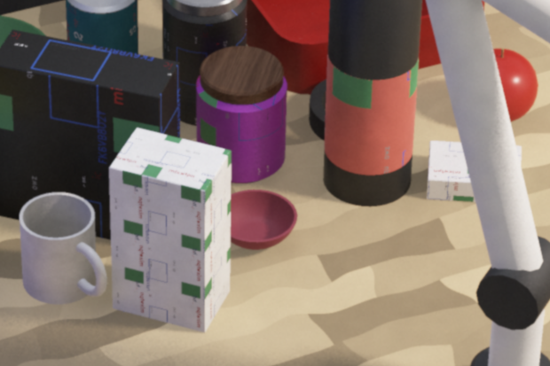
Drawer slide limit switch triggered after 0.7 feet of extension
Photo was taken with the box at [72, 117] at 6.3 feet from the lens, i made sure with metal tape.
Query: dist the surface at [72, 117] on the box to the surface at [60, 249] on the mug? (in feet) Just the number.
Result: 0.3
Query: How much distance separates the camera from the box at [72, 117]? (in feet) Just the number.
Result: 6.3
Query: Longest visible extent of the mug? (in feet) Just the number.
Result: 0.3
